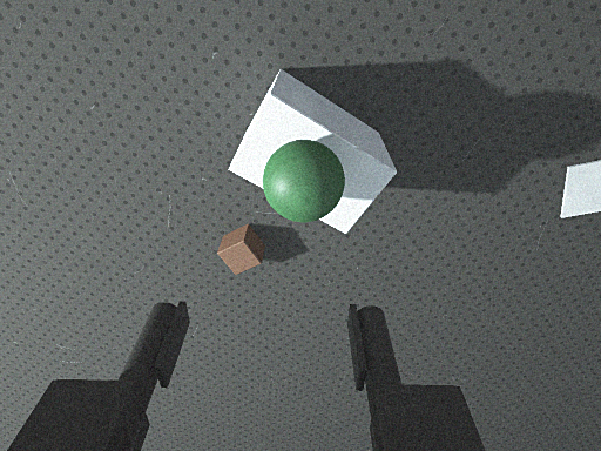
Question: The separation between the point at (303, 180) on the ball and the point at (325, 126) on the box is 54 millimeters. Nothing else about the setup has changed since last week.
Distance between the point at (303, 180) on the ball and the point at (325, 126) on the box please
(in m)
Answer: 0.054 meters

